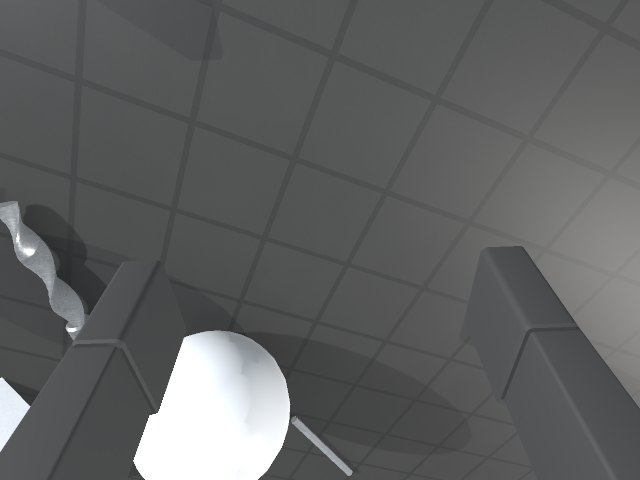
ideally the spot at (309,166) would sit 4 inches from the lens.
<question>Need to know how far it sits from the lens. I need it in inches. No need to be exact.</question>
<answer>Approximately 6 inches.</answer>
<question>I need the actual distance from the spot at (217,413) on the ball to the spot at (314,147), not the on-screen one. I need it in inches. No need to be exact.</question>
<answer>~4 inches</answer>
